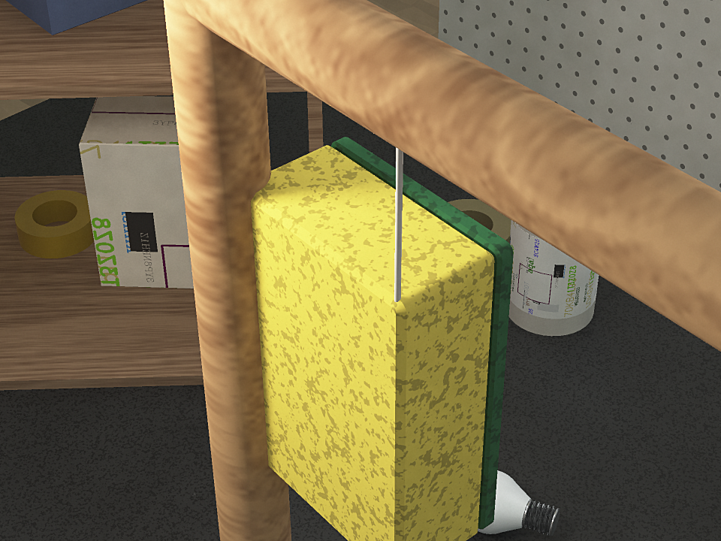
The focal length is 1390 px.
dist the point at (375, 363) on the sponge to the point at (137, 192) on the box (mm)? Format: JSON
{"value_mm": 555}
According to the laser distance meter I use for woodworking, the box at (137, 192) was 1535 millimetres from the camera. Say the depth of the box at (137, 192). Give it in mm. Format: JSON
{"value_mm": 1535}
